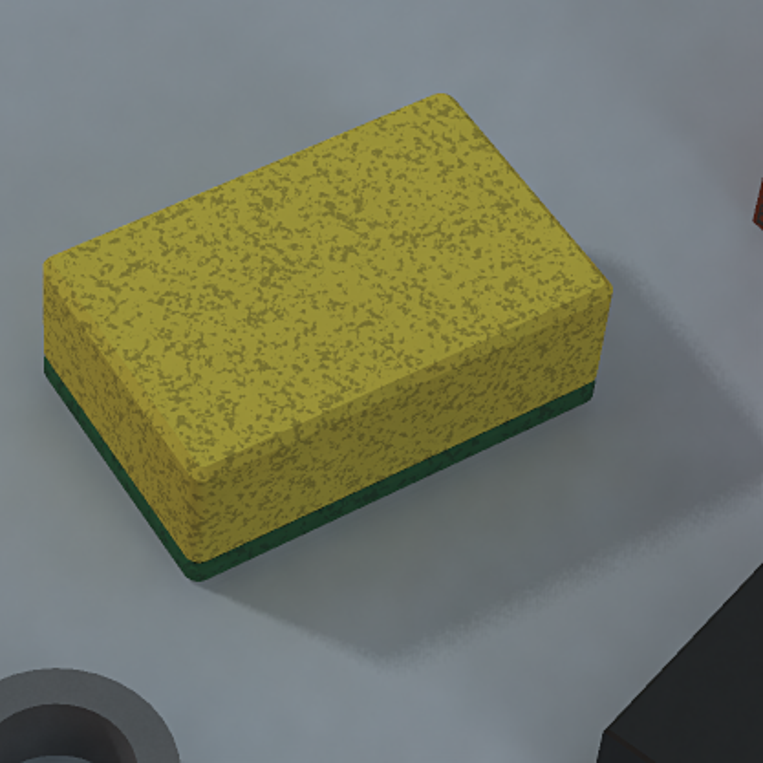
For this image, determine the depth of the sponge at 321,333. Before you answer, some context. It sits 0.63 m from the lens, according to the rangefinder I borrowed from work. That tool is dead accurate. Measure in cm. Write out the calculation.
Depth ~ 63.0 cm (as stated)
There's nothing to calculate: the depth is 63.0 cm.
